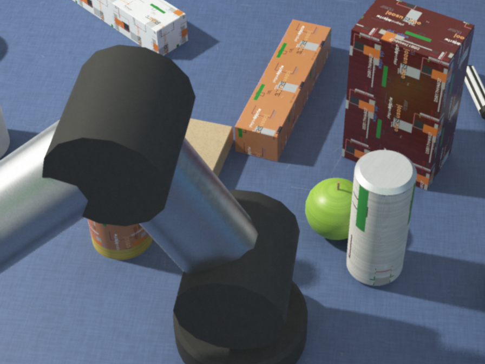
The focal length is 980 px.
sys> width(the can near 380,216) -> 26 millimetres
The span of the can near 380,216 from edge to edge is 26 millimetres.
